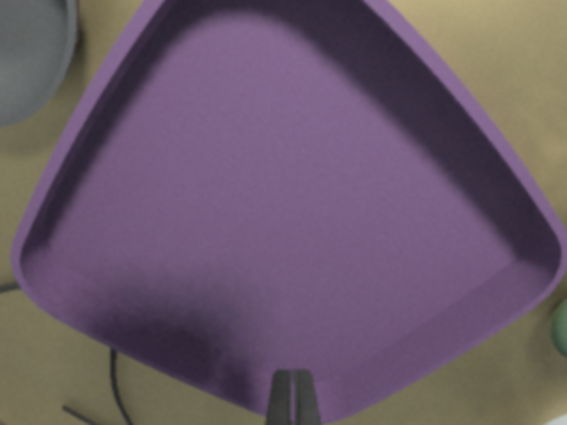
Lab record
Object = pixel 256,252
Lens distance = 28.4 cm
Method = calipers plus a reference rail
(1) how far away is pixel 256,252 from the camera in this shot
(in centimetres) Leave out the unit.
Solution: 28.4
